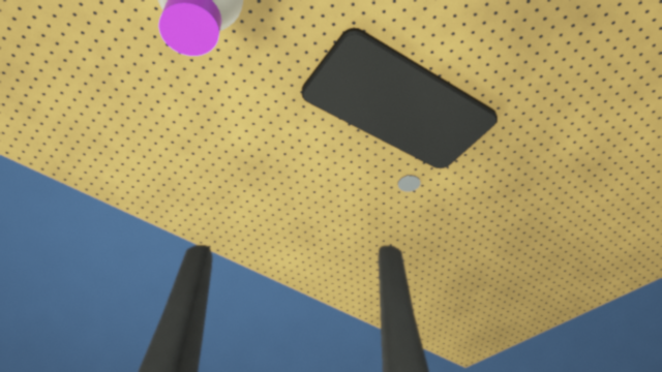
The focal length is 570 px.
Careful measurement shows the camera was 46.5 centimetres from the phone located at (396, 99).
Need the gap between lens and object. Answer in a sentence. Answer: No need to estimate: it's 46.5 centimetres.
